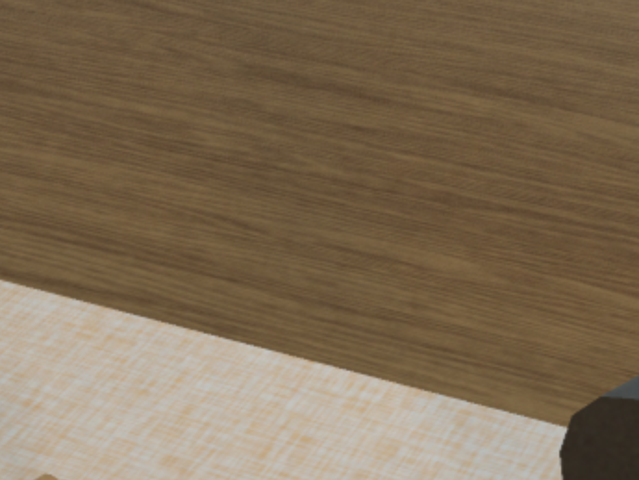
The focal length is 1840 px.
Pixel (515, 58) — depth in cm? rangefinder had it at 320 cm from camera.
320 cm

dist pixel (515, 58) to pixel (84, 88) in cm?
74.4 cm

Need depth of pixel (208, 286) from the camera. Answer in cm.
256.6 cm

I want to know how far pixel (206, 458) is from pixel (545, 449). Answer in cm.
19 cm

